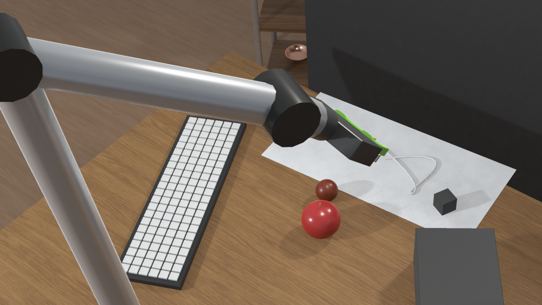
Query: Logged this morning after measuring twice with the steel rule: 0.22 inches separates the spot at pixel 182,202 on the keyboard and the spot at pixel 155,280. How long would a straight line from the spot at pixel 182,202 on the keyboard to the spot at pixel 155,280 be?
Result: 0.22 inches can't be right. It looks like about 7.3 inches.
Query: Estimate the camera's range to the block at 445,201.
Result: Roughly 70.3 inches.
